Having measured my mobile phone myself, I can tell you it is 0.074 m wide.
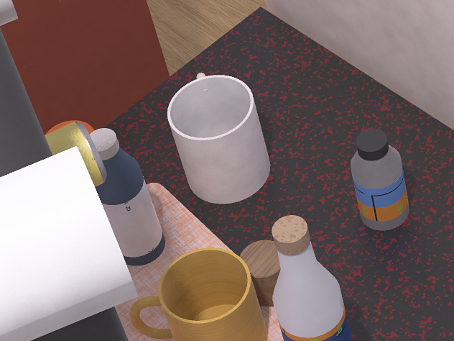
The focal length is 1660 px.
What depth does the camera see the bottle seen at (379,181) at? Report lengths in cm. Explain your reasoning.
Actual size ~ 4.8 cm
Opposite edges: (354, 183), (403, 175)
Size in the image = sqrt((403 - 354)**2 + (183 - 175)**2) = 50 px
Depth = focal length * actual size / size in the image = 1660 * 4.8 / 50 = 159.4 cm
